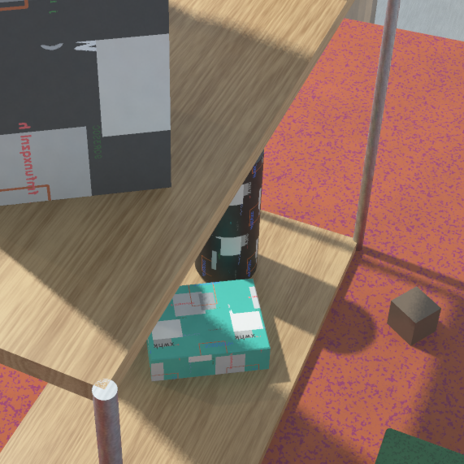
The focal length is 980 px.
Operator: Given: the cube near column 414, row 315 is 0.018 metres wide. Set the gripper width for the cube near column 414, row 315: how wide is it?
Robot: 0.018 metres
